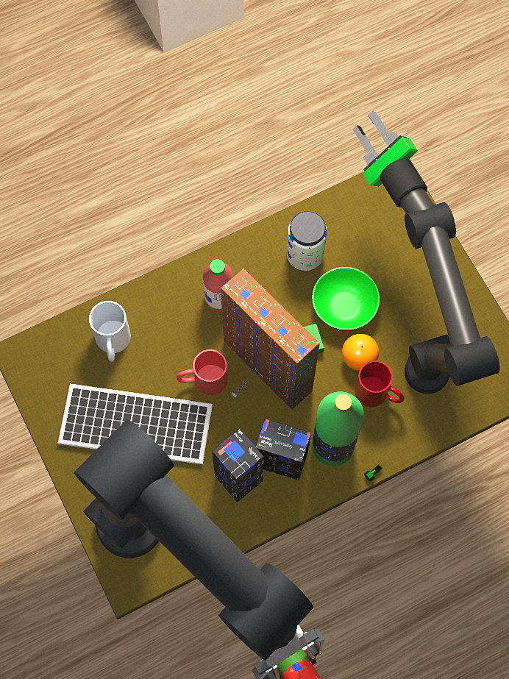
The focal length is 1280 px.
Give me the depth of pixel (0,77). 3.75m
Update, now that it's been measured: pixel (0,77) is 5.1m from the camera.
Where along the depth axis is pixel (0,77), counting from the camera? 5.1m
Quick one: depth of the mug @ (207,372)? 3.64m
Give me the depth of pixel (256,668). 2.98m
